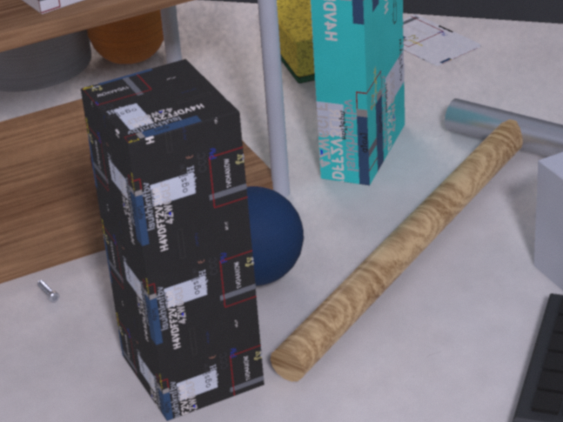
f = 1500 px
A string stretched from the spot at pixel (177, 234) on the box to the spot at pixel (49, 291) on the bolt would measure 208 millimeters.
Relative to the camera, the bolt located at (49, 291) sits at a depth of 1037 millimeters.
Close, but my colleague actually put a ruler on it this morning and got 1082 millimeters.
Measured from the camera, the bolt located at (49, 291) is 1082 millimeters away.
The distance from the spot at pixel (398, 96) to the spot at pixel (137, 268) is 382 millimeters.
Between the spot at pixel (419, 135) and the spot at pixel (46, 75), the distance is 346 millimeters.
